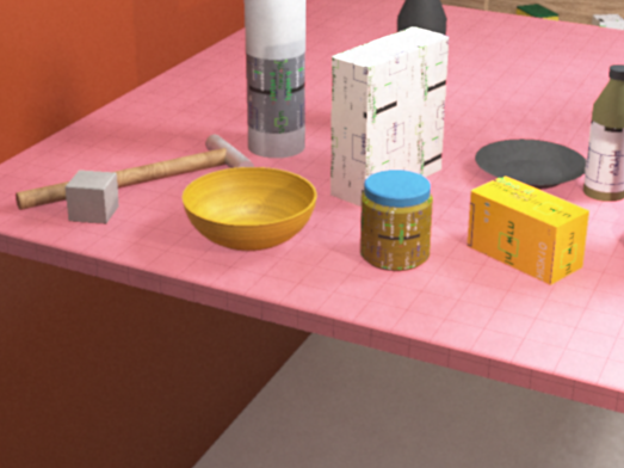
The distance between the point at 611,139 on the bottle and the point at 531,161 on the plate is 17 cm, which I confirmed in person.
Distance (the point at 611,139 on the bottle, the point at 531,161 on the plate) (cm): 17
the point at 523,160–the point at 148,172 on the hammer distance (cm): 54
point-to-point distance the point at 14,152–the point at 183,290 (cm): 45
